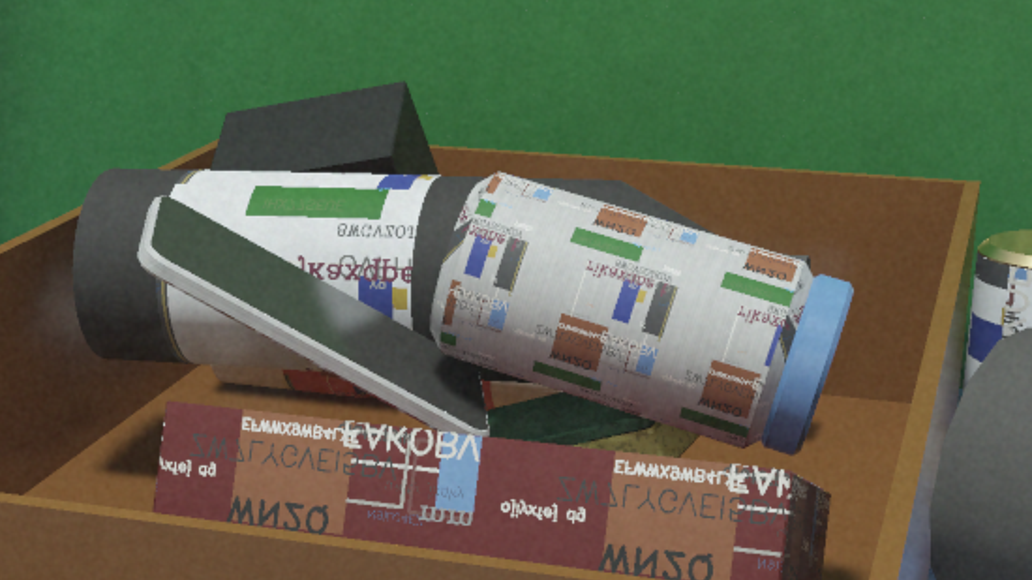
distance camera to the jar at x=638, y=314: 0.8 m
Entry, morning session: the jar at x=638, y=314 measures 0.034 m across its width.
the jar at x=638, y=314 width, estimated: 0.034 m
